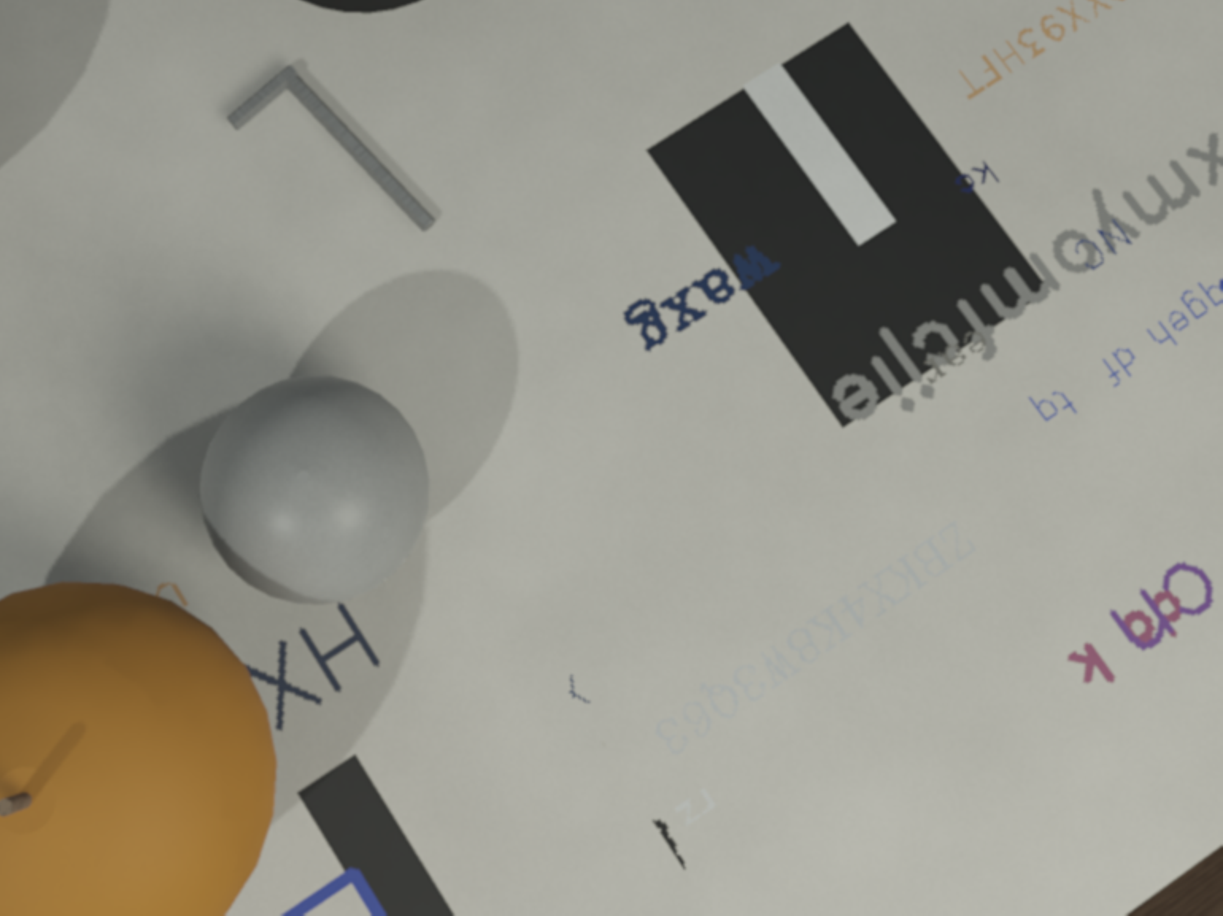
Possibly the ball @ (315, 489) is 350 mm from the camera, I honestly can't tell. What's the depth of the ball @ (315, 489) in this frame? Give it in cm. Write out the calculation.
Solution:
True size ~ 4.1 cm
Endpoints: (200, 489), (428, 489)
Size in pixels = 428 - 200 = 228 px
Focal length ~ 1500 px
Depth = focal length * true size / size in pixels = 1500 * 4.1 / 228 = 27.0 cm
